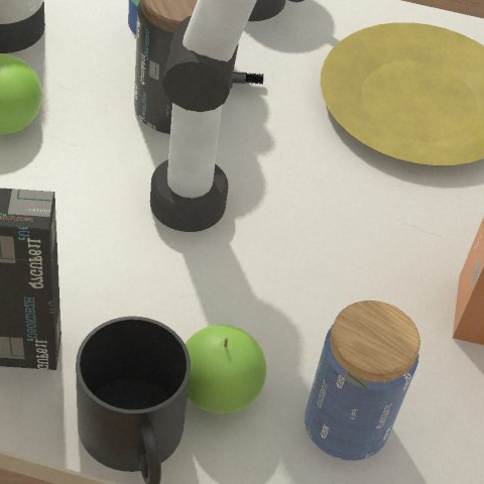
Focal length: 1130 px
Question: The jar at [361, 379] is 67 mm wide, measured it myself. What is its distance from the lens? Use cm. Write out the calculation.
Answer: Actual size = 6.7 cm (from the question)
Edge pixels: (318, 366), (404, 394)
Size in the image = √((404 - 318)² + (394 - 366)²) = 90 px
Distance = focal length × actual size / size in the image = 1130 × 6.7 / 90 = 84.1 cm
